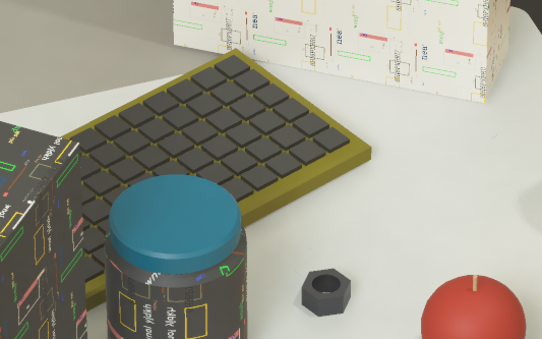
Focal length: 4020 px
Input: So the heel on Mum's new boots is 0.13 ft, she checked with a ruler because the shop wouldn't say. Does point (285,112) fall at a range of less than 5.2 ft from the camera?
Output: nope
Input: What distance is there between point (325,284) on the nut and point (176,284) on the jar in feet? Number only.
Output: 0.5
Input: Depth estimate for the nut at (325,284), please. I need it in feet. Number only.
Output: 7.8
